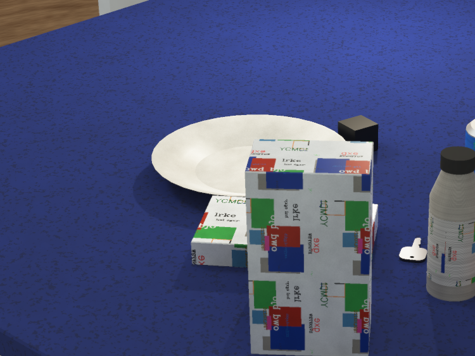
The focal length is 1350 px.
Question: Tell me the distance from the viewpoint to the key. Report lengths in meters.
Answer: 1.255 metres

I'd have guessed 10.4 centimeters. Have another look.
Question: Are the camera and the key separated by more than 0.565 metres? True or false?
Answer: True

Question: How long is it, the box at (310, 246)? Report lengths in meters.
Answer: 0.177 metres

